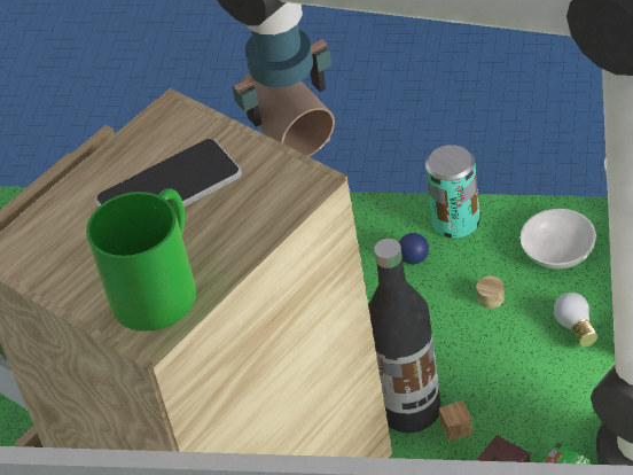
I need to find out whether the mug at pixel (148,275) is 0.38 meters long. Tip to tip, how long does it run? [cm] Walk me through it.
Depth: about 166.8 cm
Opposite edges: (131, 193), (151, 330)
Size in the image = sqrt((151 - 131)^2 + (330 - 193)^2) = 138 px
Focal length: about 1750 px
Physical size = depth * size in the image / focal length = 166.8 * 138 / 1750 = 13.2 cm
